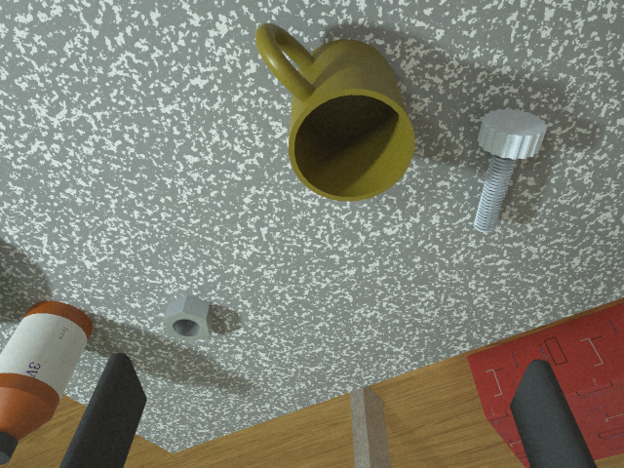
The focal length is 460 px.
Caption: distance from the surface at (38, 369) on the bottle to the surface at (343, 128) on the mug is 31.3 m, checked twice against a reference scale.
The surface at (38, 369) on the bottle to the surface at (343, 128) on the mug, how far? Roughly 31.3 cm. The 31.3 m figure must have the wrong number or unit.
